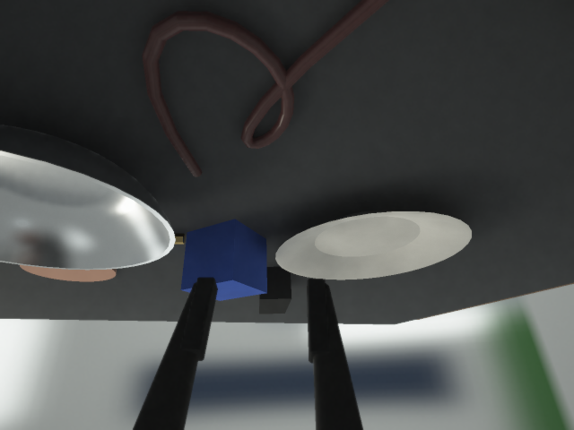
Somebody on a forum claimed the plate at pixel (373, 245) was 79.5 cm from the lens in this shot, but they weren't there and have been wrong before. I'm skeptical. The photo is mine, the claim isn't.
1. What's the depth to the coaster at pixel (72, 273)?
about 34.6 cm
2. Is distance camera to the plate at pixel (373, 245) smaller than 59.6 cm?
yes
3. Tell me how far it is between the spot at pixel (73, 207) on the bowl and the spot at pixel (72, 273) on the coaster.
about 17 cm
